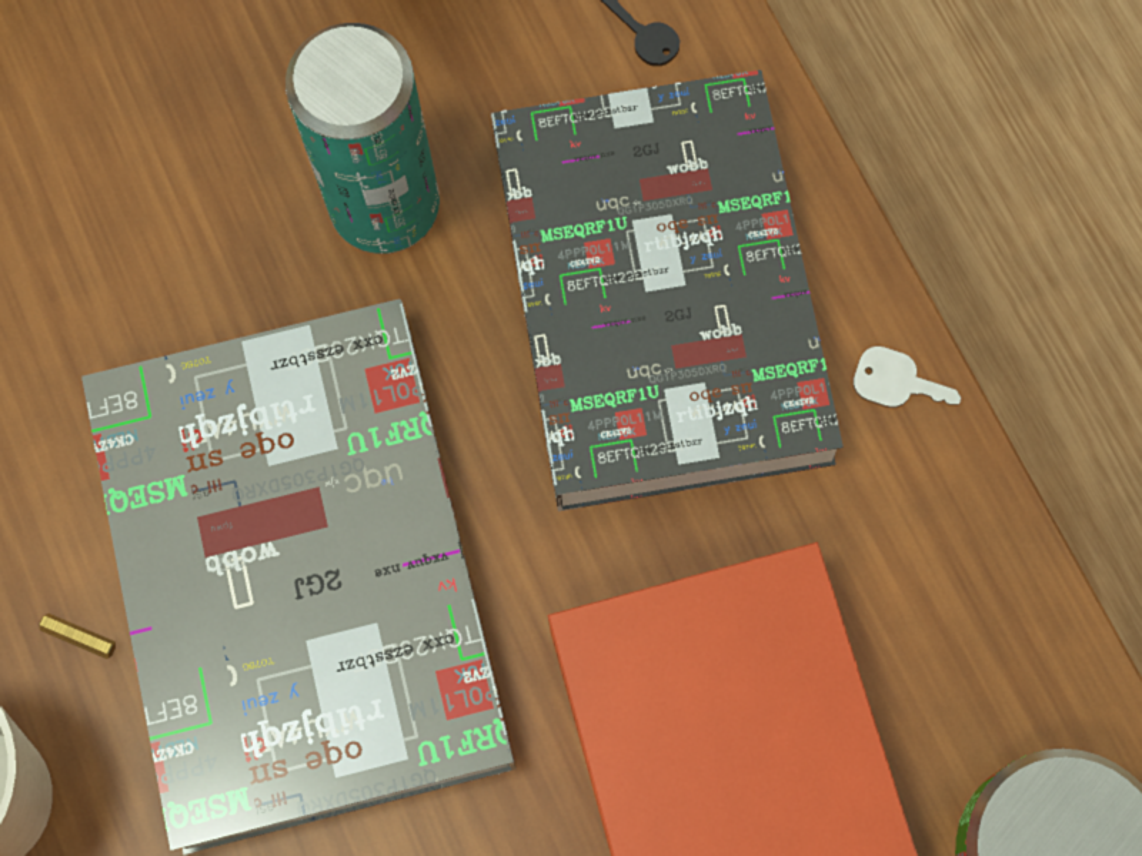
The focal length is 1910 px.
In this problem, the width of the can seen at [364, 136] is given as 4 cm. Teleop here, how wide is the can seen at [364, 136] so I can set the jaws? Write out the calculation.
Real size ~ 4.0 cm, as given
Answer: 4.0 cm
